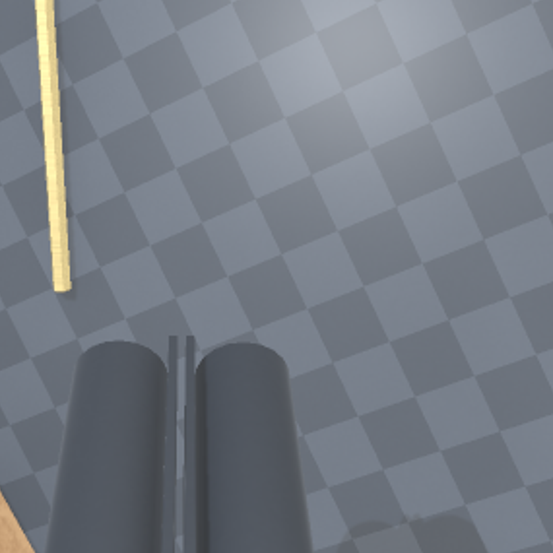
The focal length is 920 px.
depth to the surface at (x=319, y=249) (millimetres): 167
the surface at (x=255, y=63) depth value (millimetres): 160
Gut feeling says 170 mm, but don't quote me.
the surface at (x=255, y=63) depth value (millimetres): 160
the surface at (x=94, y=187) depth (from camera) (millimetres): 170
